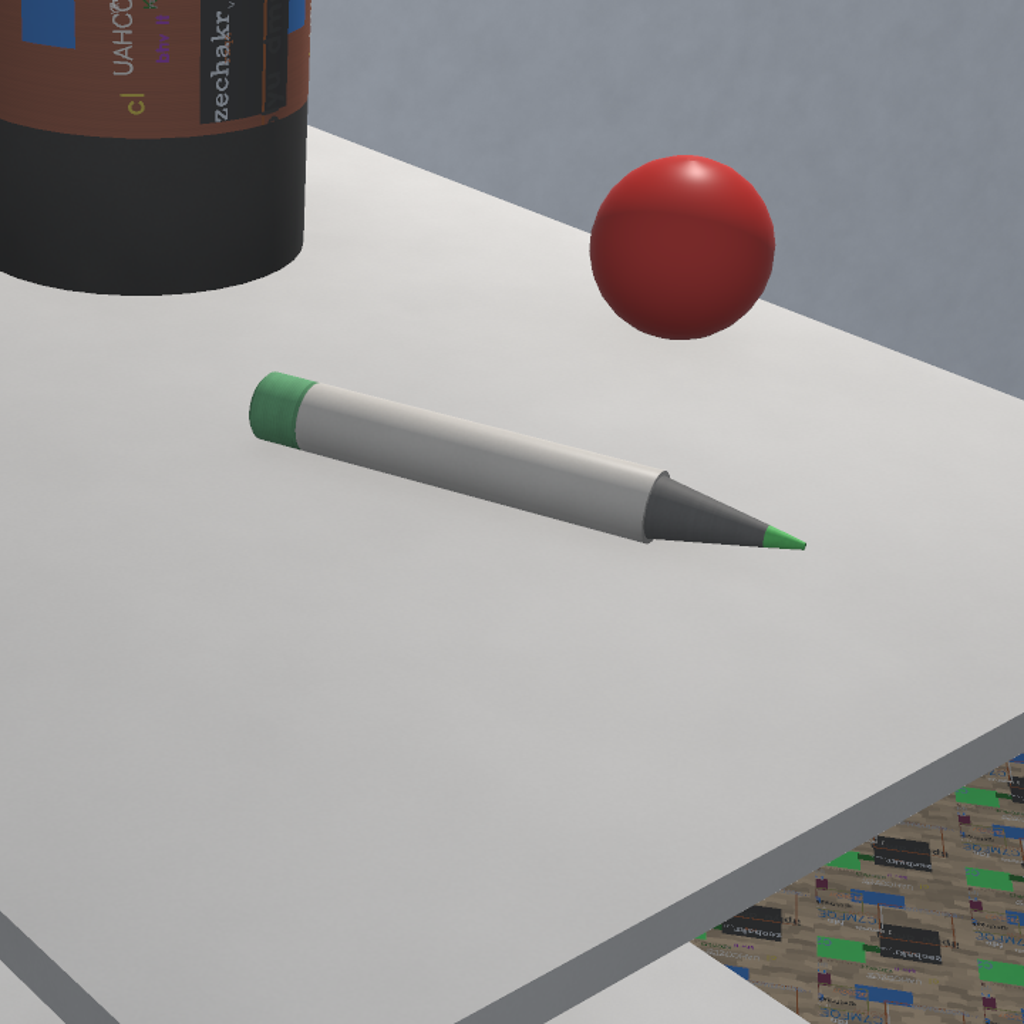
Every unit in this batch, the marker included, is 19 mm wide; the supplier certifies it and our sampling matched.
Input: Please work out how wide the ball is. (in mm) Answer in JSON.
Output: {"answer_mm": 57}
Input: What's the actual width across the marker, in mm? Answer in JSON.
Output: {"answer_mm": 19}
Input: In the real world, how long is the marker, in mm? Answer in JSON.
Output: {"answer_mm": 156}
